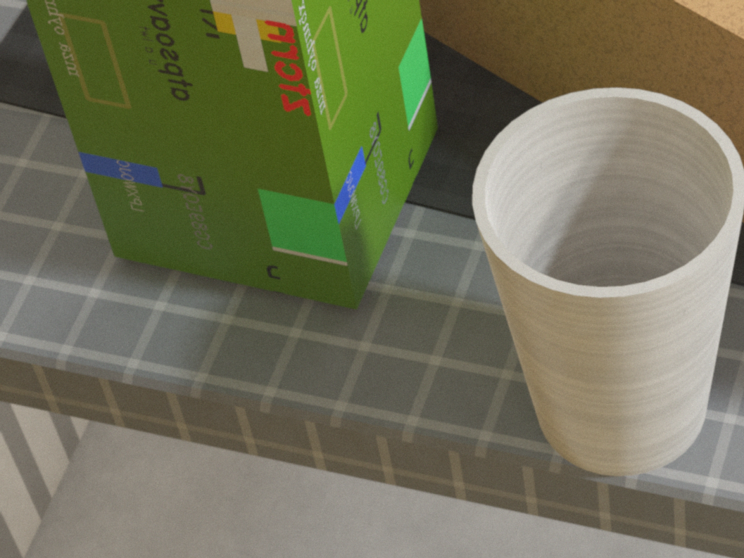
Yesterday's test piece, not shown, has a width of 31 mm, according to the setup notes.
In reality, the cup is 61 mm wide.
